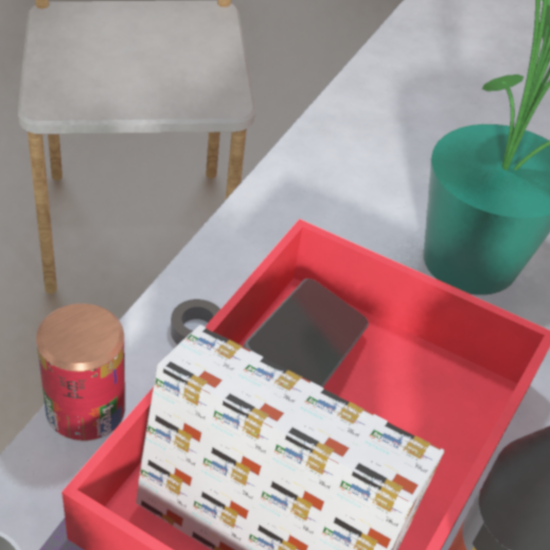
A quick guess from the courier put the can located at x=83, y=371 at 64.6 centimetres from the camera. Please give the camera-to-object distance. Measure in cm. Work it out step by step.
Physical span: about 7.0 cm
Endpoints: (40, 372), (123, 371)
Span in pixels = sqrt((123 - 40)^2 + (372 - 371)^2) = 83 px
Focal length: about 940 px
Distance from the camera = focal length * physical span / span in pixels = 940 * 7.0 / 83 = 79.3 cm
